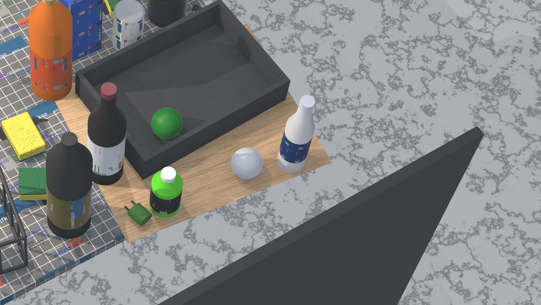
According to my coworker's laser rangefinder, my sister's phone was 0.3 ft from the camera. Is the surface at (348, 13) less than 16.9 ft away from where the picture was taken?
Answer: Yes.
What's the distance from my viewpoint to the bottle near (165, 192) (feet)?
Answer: 8.5 ft.
